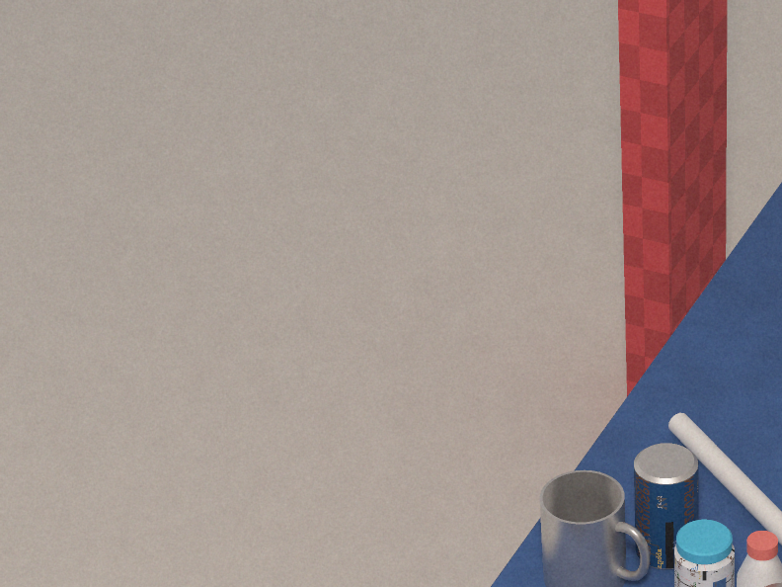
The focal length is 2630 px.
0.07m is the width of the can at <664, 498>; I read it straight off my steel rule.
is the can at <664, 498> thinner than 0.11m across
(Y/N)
Y
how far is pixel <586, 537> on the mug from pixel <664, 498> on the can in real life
Approximately 0.1m
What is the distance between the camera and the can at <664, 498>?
Approximately 2.94m
